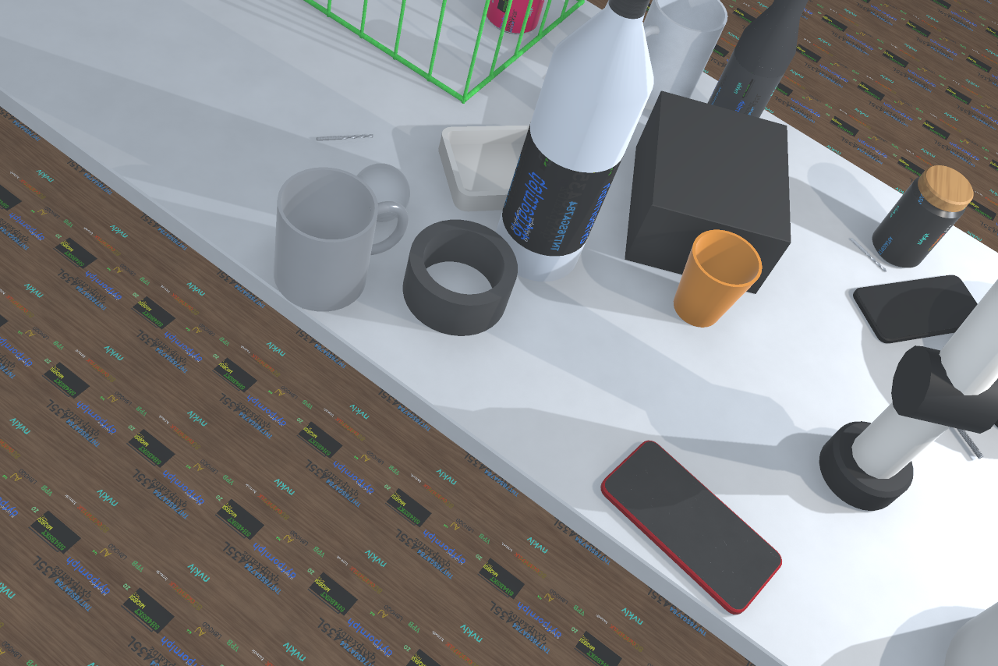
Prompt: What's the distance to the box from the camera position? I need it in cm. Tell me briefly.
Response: Approximately 100.4 centimetres.

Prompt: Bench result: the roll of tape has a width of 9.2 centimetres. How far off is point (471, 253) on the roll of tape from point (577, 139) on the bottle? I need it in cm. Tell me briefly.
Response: 17.1 centimetres

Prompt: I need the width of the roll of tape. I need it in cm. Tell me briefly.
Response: 9.2 centimetres

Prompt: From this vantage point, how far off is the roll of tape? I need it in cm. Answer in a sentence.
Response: That's 92.6 centimetres.

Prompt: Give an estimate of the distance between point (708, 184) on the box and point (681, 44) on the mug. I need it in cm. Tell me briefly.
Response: Straight line: 19.6 centimetres.

